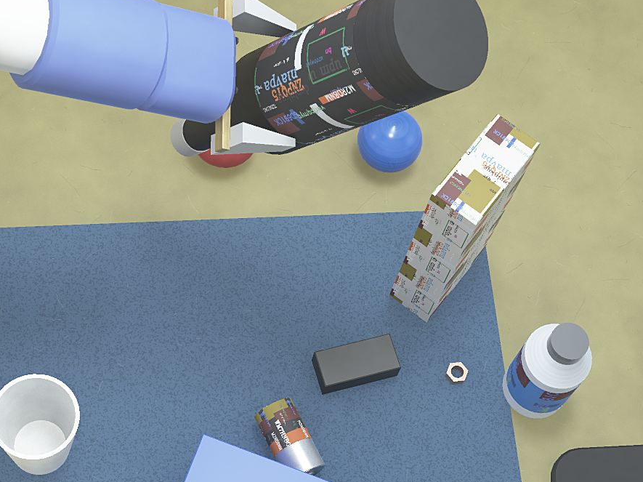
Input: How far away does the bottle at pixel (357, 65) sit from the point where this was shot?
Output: 93.1 centimeters
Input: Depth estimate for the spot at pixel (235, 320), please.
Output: 125.1 centimeters
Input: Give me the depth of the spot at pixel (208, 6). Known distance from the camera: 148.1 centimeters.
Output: 148.1 centimeters
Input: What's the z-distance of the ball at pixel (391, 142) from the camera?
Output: 137.9 centimeters
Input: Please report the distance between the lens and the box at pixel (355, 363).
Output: 132 centimeters
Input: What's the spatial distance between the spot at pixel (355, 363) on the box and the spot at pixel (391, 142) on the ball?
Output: 20.8 centimeters
